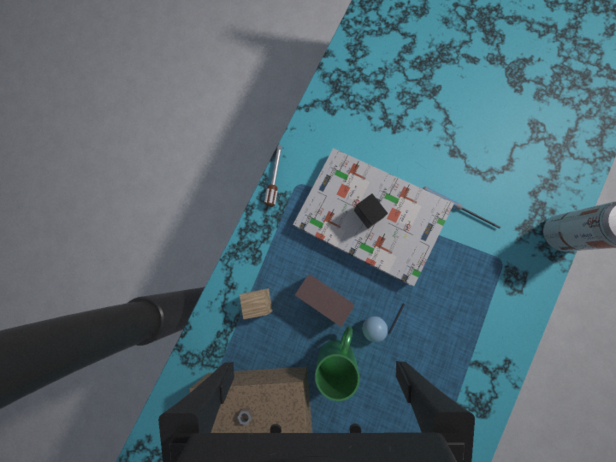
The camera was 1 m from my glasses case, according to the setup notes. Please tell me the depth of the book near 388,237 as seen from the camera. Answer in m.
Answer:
Its depth is about 0.506 m.
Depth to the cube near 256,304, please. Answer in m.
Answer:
Somewhere near 0.497 m.
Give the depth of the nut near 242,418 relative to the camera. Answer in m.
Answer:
Around 0.443 m.
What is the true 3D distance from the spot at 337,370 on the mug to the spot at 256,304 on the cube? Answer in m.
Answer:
I get 0.187 m.
